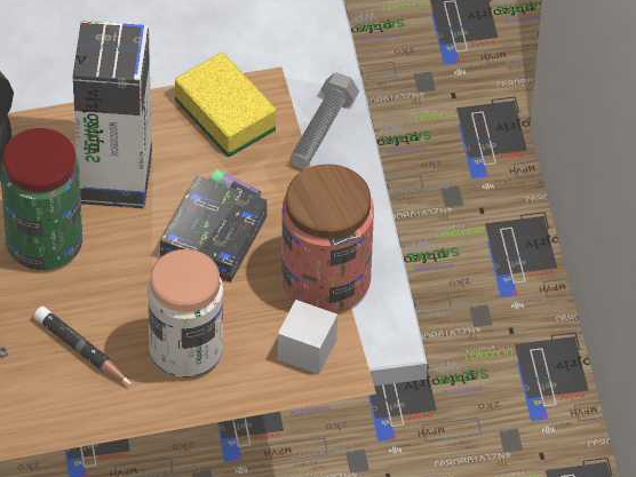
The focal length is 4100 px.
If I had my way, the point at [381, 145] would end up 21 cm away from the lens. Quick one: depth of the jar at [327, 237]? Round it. about 380 cm
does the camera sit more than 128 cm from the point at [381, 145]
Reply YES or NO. YES
